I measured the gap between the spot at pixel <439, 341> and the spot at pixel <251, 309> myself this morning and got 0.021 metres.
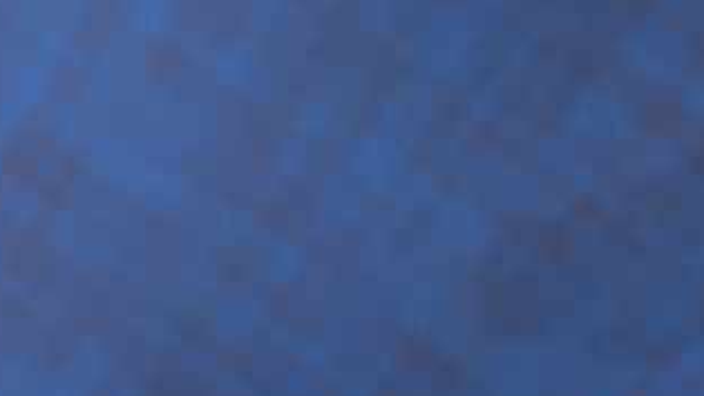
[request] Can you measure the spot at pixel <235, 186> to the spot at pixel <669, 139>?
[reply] 0.045 metres
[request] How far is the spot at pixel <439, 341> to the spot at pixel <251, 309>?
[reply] 0.021 metres
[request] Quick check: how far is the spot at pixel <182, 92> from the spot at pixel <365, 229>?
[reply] 0.024 metres
